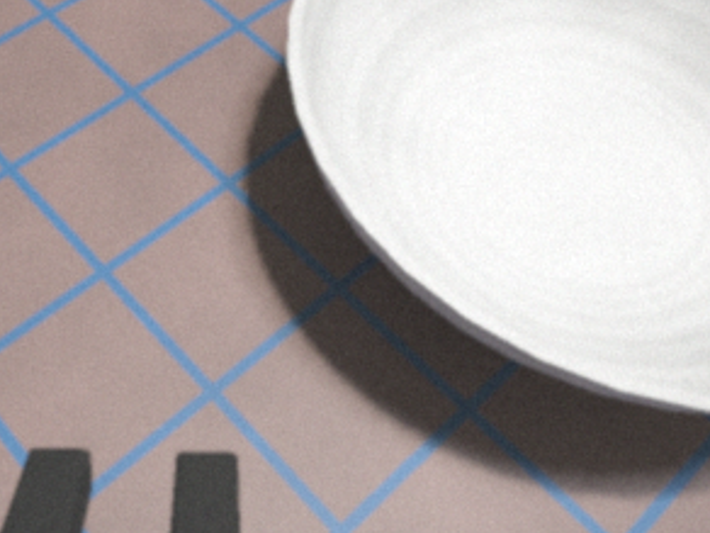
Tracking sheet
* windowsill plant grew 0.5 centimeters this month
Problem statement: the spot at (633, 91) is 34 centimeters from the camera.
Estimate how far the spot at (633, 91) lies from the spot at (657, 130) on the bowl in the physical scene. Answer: 2 centimeters
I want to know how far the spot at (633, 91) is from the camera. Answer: 34 centimeters
